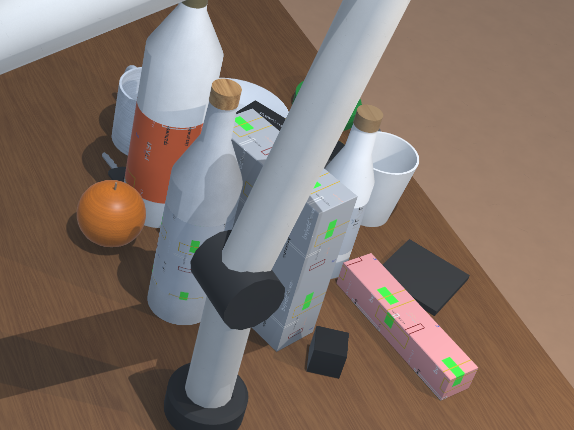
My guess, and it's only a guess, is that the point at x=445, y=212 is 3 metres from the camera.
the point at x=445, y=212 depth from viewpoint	2.75 metres.
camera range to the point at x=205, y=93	1.29 metres.
